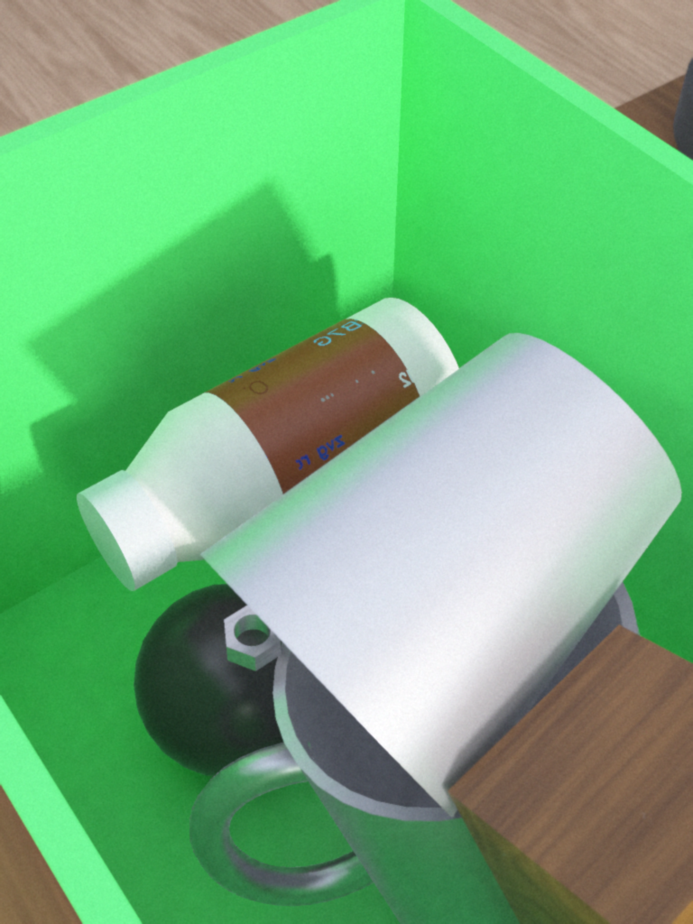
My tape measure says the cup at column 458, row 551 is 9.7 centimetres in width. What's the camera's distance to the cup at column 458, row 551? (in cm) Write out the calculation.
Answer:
True size ≈ 9.7 cm, as given
Endpoints: (326, 685), (623, 401)
Size in pixels = sqrt((623 - 326)^2 + (685 - 401)^2) = 411 px
Focal length ≈ 1150 px
Distance = focal length * true size / size in pixels = 1150 * 9.7 / 411 = 27.1 cm
